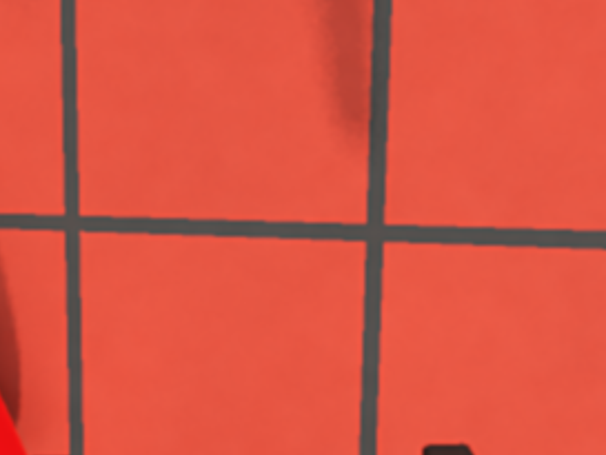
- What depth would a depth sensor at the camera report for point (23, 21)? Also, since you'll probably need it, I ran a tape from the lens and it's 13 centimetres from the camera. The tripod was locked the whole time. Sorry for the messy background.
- The depth is 13 centimetres.
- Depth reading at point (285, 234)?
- It's 12.6 centimetres away.
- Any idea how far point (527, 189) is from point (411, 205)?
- 1.5 centimetres
